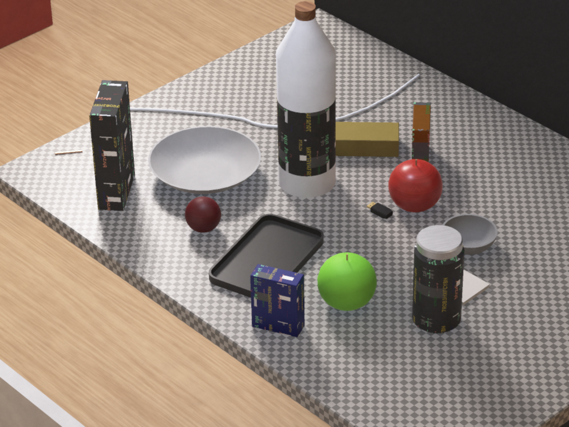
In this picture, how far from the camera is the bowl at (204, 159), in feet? 9.9
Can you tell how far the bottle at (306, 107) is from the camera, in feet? 9.3
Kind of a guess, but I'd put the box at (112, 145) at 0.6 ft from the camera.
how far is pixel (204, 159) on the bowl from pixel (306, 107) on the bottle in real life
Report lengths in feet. 0.8
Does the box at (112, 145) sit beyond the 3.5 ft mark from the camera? Yes.
